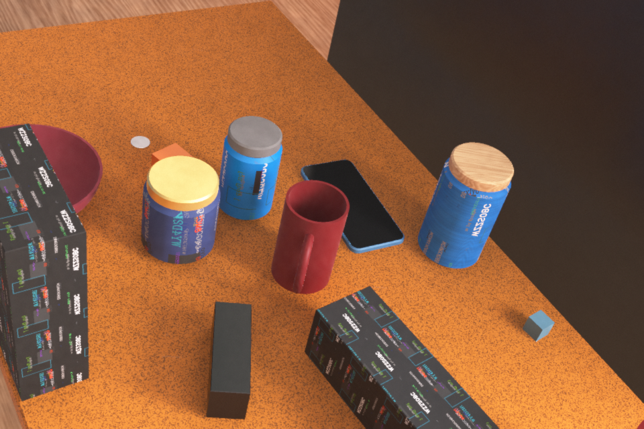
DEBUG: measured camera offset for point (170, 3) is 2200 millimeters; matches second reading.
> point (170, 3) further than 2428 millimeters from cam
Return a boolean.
false
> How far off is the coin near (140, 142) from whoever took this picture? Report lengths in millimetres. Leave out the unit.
786
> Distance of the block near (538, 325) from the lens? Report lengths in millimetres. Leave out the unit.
685
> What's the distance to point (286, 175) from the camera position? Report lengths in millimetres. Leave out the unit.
793
